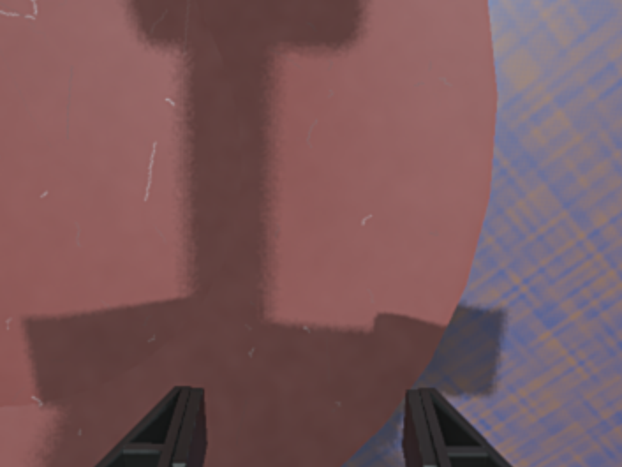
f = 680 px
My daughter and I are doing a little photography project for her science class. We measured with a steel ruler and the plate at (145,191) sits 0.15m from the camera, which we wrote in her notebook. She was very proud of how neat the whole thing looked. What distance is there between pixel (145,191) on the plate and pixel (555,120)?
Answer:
0.092m
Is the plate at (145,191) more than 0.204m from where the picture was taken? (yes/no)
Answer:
no
